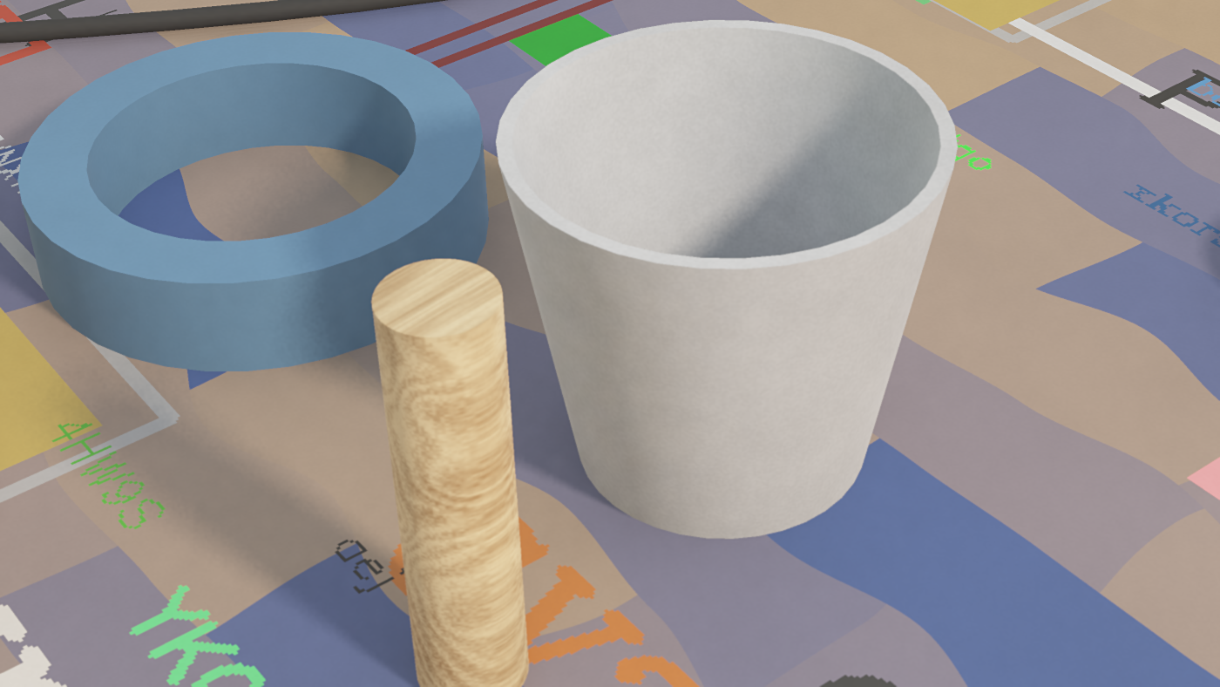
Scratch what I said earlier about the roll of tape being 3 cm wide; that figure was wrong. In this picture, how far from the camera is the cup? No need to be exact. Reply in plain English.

Its depth is about 36 cm.

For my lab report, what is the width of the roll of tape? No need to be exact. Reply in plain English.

Somewhere near 10 cm.

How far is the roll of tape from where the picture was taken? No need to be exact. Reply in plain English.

Estimated at 43 cm.

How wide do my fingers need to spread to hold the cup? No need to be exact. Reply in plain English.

Approximately 8 cm.

